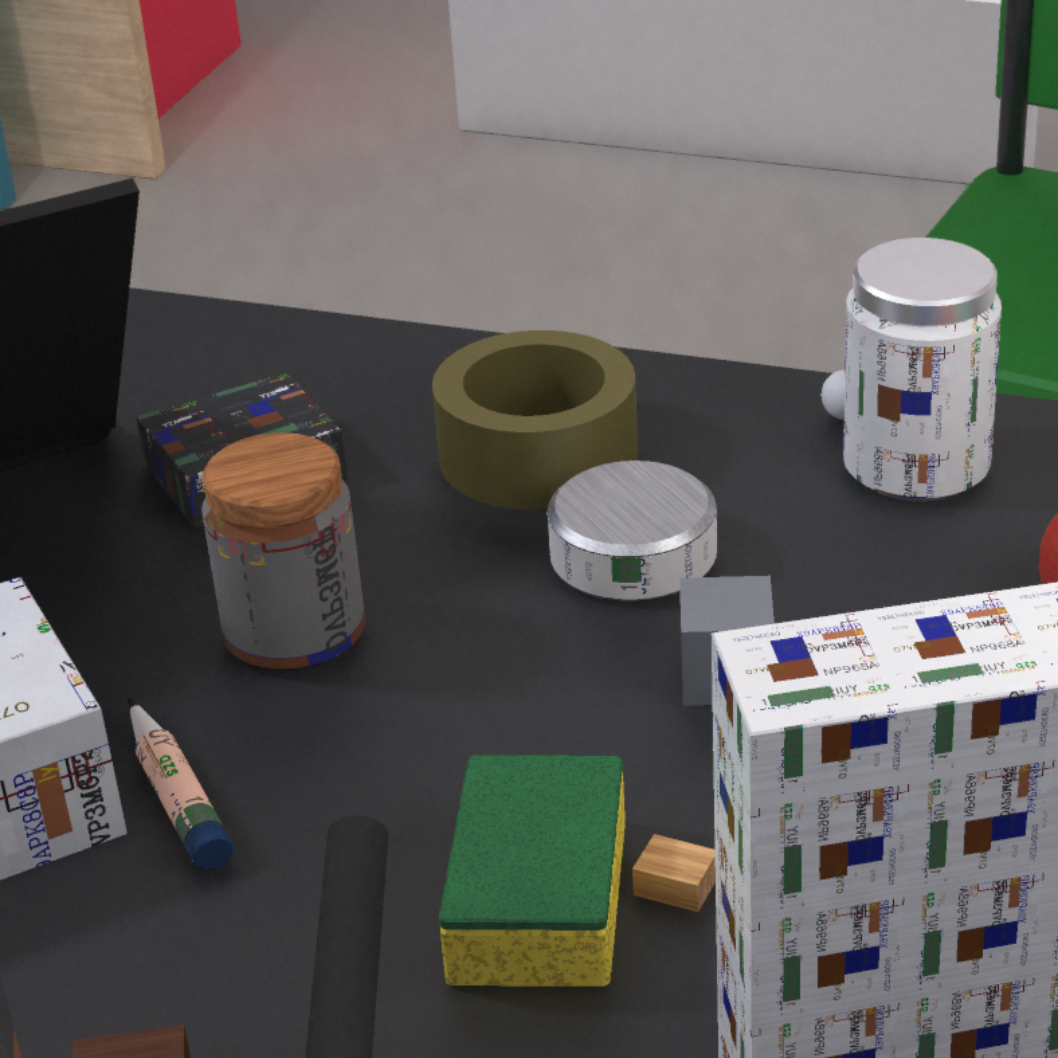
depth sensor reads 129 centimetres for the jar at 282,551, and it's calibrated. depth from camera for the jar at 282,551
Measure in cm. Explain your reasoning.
Depth = 129.0 cm, as given
Answer: 129.0 cm
